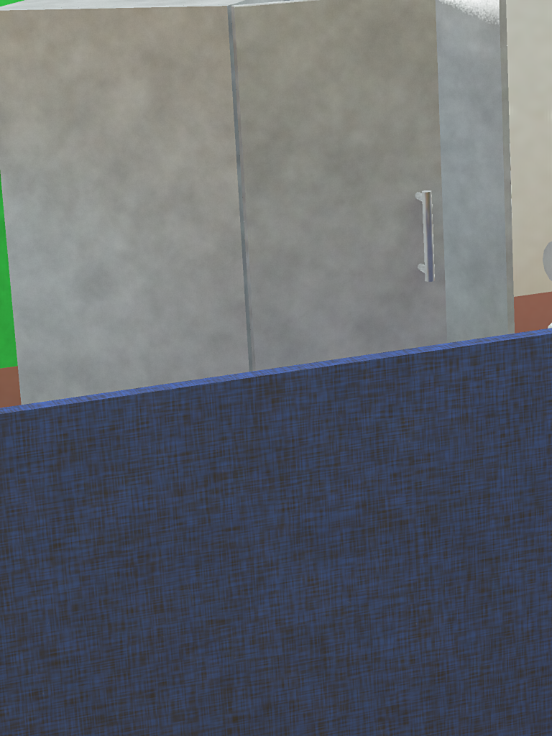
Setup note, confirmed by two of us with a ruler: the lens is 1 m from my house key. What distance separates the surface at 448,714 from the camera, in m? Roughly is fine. 2.2 m
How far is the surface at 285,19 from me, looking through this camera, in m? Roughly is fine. 2.4 m
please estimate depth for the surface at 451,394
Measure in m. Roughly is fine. 2.1 m
